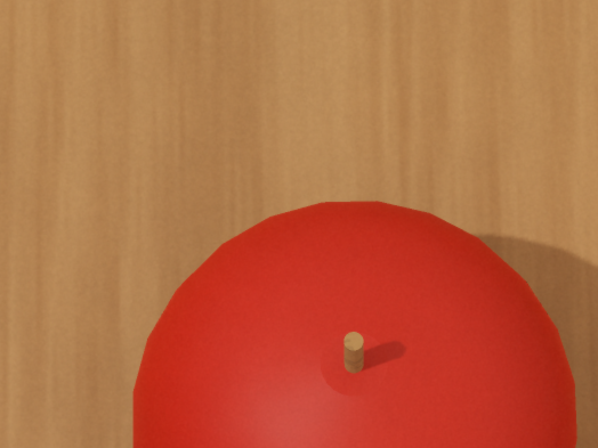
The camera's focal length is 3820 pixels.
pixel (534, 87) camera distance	56.8 cm.
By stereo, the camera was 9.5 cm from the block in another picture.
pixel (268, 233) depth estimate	51.3 cm.
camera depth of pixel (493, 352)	50.1 cm.
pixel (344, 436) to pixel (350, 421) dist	0.2 cm.
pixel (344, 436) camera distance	49.4 cm.
